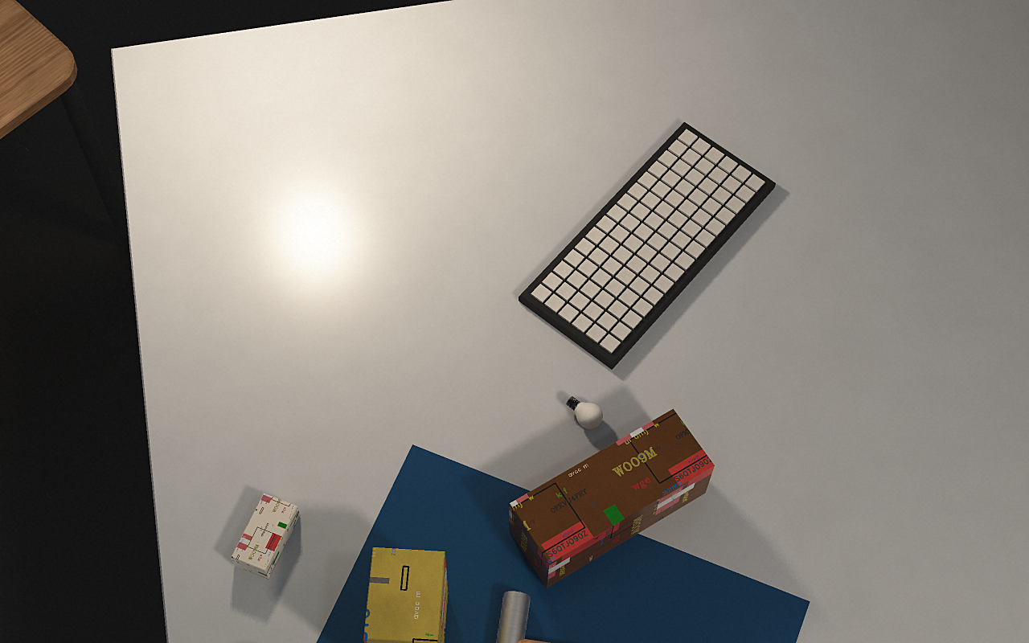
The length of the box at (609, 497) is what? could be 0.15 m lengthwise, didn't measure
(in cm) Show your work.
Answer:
Distance from the camera ≈ 157.7 cm
Endpoints: (521, 549), (698, 443)
Size in the image = sqrt((698 - 521)^2 + (549 - 443)^2) = 206 px
Focal length ≈ 1590 px
True size = distance from the camera * size in the image / focal length = 157.7 * 206 / 1590 = 20.4 cm
